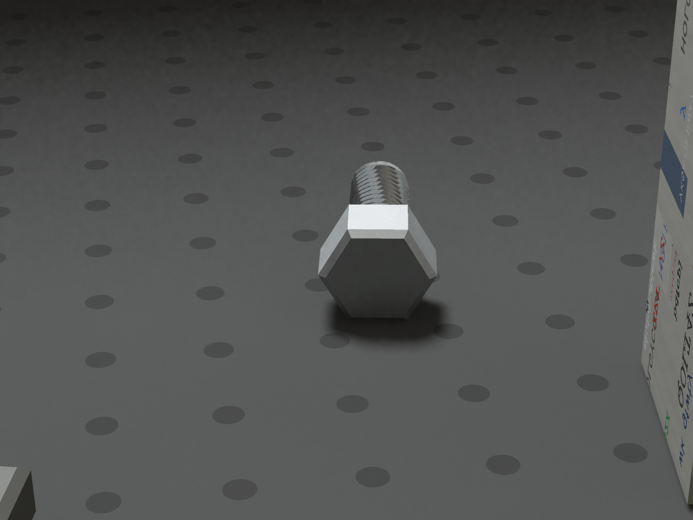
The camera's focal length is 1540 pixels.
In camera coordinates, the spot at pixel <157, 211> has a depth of 43.2cm.
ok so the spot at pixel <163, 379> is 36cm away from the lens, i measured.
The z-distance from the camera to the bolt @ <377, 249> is 37.3cm.
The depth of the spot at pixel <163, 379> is 36cm.
